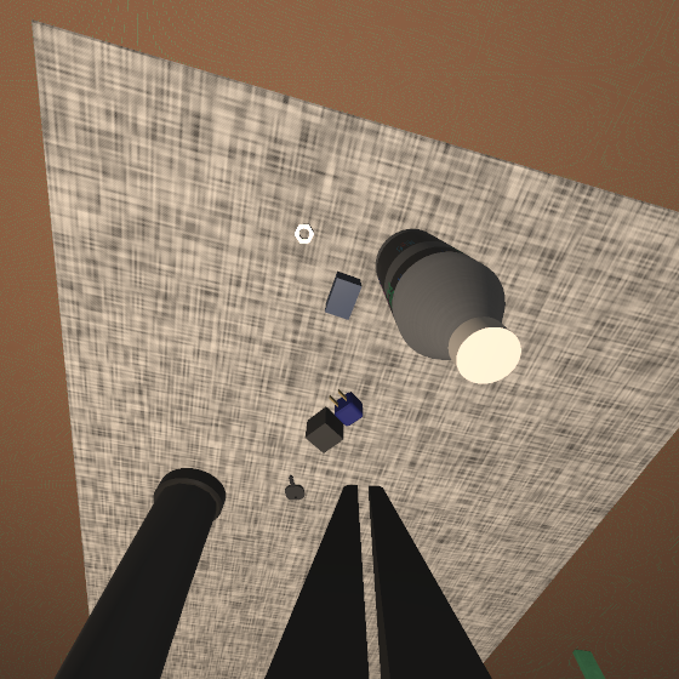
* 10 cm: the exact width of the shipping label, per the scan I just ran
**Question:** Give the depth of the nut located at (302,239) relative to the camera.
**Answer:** around 32 cm

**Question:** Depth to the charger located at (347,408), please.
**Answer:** around 38 cm

